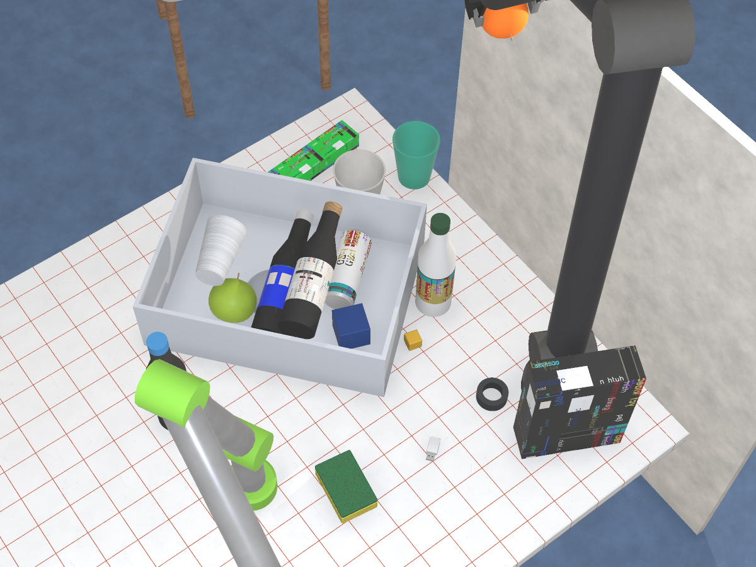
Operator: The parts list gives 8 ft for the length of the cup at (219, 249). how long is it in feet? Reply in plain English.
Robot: I think there's been a mix-up: it looks like 0.4 ft, not 8 ft.
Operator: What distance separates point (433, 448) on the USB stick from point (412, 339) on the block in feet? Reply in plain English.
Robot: Straight line: 0.6 ft.
